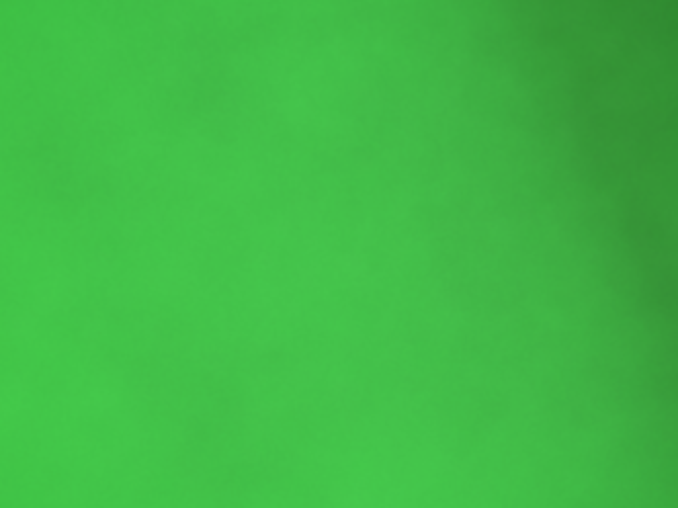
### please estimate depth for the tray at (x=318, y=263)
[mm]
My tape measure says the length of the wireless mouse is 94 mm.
206 mm

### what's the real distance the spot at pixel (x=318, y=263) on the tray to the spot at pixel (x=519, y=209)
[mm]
37 mm

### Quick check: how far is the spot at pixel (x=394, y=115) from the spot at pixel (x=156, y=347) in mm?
60 mm

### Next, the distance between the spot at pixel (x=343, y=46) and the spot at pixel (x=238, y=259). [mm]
42 mm

